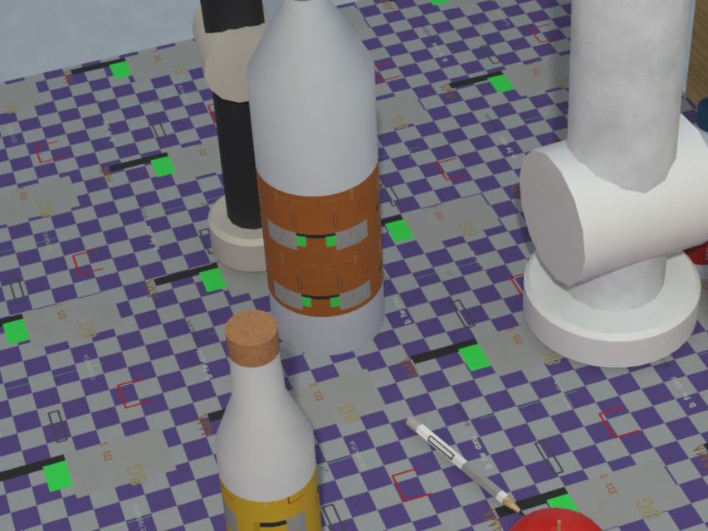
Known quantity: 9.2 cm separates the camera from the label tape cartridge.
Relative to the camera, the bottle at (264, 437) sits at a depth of 96 cm.
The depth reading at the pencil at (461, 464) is 114 cm.
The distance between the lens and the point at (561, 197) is 114 cm.
